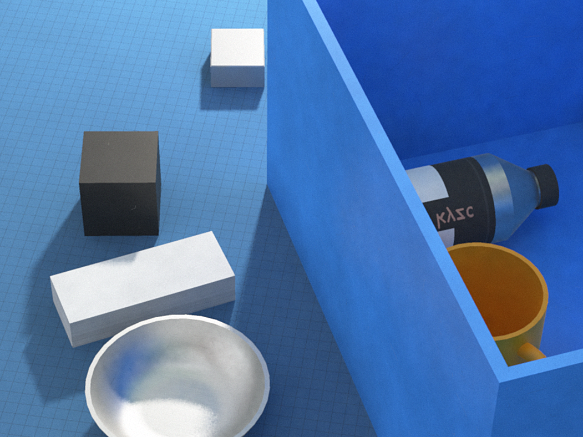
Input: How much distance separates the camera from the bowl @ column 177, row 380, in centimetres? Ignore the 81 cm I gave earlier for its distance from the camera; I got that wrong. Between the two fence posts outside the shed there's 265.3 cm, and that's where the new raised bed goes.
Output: 107.3 cm.
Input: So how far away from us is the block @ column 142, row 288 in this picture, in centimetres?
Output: 110.1 cm.
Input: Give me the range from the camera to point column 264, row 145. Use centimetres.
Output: 123.6 cm.
